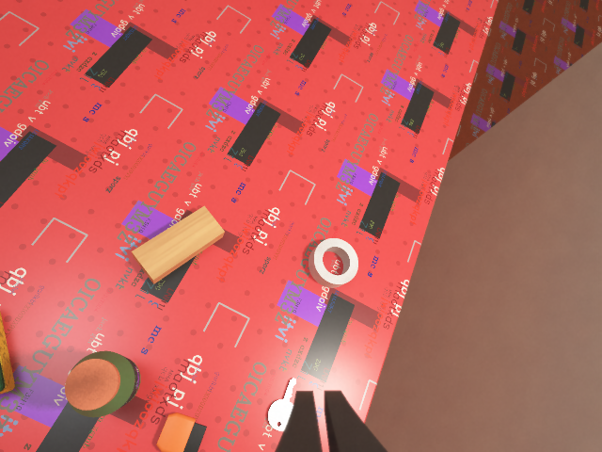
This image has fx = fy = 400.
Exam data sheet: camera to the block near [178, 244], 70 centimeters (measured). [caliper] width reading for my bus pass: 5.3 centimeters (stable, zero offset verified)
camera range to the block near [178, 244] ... 70 centimeters
